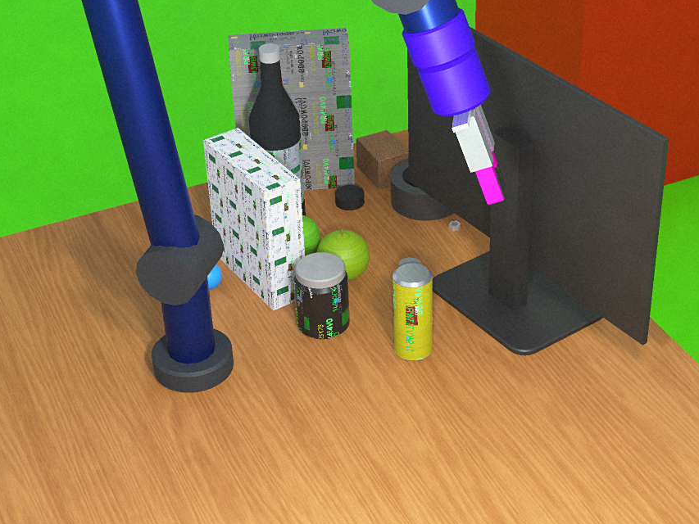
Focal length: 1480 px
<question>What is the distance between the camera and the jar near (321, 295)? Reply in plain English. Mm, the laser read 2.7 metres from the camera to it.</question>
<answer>Using the given value, 2.7 metres.</answer>
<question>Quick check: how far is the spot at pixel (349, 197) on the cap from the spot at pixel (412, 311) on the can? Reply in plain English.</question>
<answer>I get 0.54 metres.</answer>
